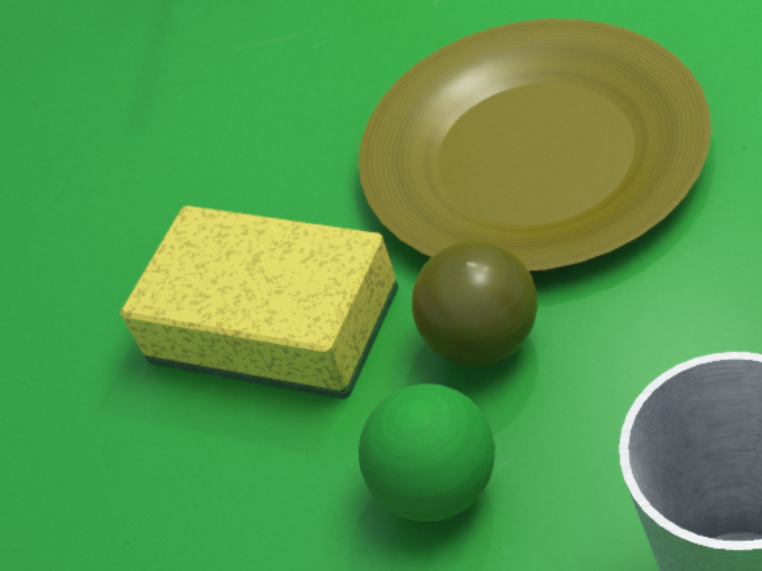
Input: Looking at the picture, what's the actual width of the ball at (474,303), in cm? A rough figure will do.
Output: 5 centimeters.
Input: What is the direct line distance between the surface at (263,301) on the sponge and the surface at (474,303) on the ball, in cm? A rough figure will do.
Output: 10 centimeters.
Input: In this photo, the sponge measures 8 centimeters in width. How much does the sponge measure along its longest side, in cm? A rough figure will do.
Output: 12 centimeters.
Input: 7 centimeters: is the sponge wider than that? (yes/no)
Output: Yes.
